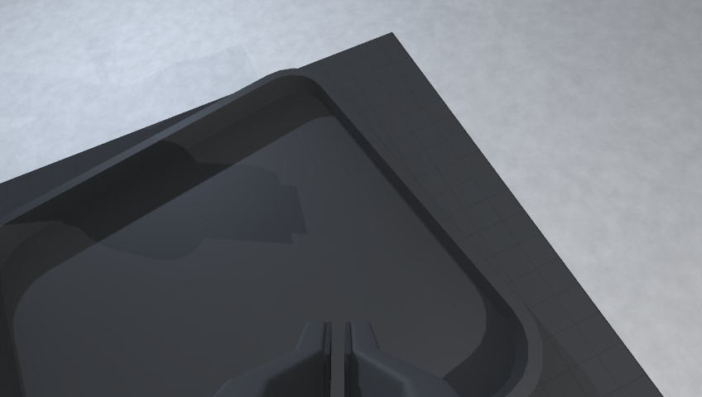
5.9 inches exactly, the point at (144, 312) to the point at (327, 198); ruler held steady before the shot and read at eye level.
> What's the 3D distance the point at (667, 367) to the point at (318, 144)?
49.5 inches
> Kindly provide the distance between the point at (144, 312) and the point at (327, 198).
5.9 inches
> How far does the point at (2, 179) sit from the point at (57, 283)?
68.1 inches
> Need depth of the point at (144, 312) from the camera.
10 inches
